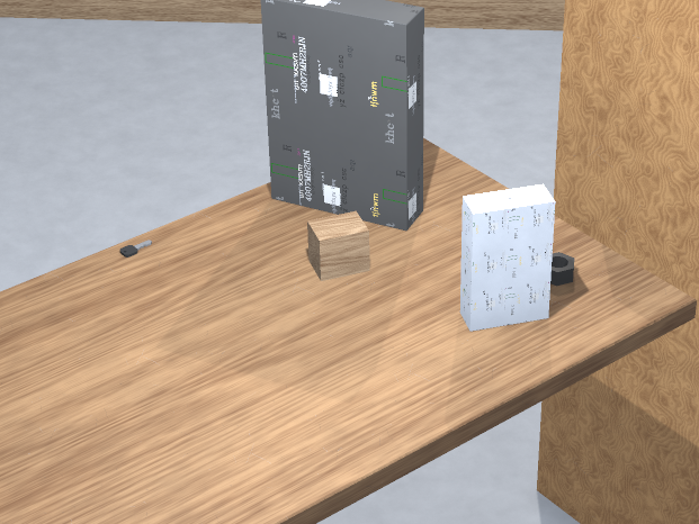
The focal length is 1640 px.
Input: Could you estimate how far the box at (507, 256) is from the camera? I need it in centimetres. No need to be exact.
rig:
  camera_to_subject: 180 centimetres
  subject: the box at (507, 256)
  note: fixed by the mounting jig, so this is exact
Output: 180
